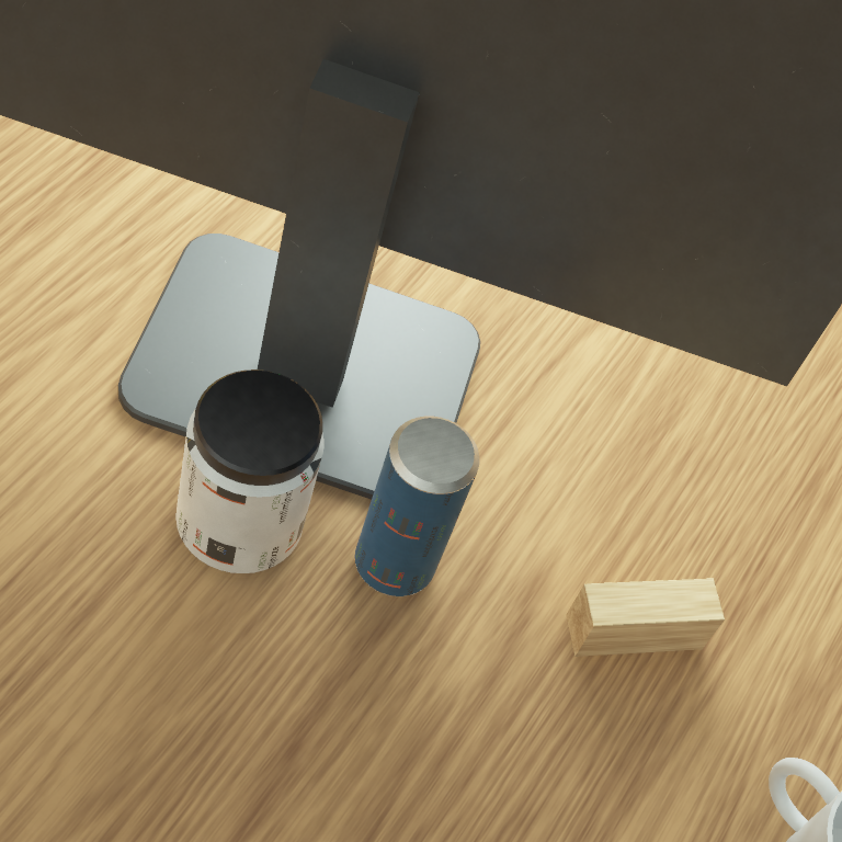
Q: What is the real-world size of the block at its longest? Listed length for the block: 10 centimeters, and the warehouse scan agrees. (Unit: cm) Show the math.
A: Real size = 10.0 cm (given)
No estimate is needed, so the answer is 10.0 cm.
